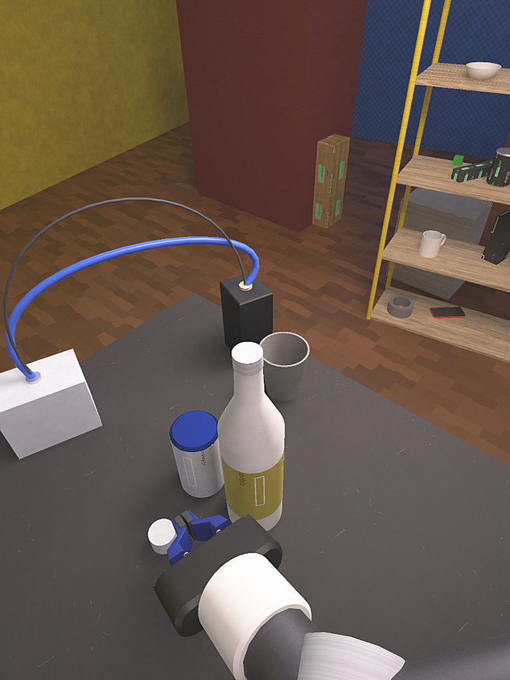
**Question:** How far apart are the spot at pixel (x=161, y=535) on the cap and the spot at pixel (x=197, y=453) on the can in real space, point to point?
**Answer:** It's about 119 millimeters.

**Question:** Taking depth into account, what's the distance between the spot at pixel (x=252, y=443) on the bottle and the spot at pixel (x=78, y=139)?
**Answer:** Straight line: 3462 millimeters.

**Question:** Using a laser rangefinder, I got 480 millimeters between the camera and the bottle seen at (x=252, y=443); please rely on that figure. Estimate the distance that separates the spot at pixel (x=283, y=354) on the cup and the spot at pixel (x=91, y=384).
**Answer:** I get 354 millimeters.

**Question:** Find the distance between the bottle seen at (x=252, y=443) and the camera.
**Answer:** The answer is 480 millimeters.

